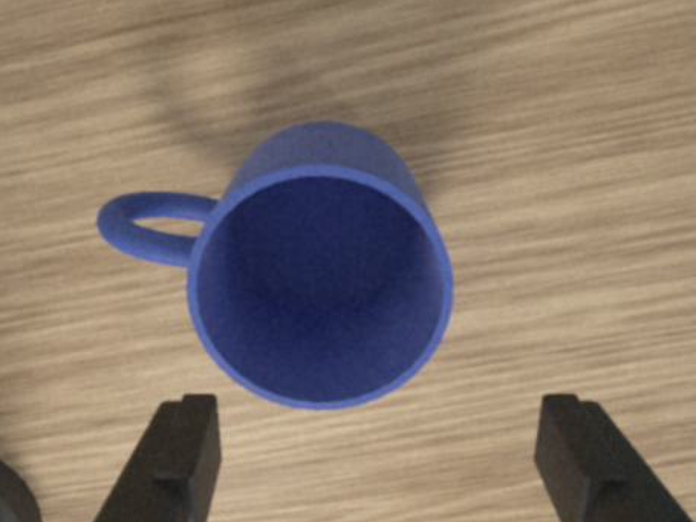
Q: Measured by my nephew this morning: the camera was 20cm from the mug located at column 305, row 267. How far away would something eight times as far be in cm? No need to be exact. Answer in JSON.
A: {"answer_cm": 160}
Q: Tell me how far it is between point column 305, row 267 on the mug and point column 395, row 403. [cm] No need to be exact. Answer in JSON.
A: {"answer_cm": 6}
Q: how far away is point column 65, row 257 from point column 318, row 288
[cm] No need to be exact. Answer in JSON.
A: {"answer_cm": 8}
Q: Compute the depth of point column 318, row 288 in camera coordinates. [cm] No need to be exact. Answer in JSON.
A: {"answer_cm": 20}
